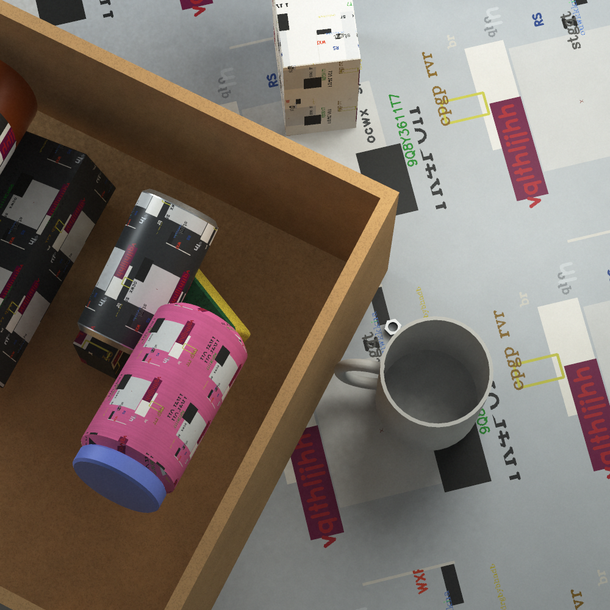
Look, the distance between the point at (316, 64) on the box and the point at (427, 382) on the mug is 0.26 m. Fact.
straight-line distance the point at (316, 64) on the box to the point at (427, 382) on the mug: 0.26 m
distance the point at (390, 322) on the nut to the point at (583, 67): 0.26 m
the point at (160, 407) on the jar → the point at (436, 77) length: 0.42 m
